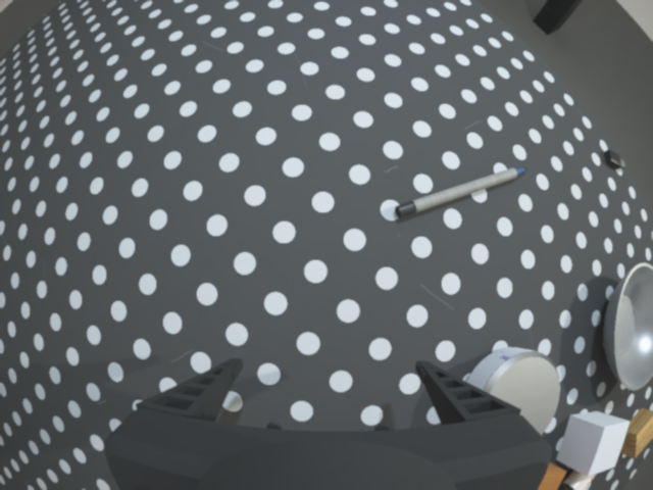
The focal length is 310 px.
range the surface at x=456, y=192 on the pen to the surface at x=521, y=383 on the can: 16 centimetres
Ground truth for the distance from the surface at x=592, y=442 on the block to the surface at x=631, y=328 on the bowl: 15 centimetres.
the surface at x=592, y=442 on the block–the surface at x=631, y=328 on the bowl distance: 15 centimetres
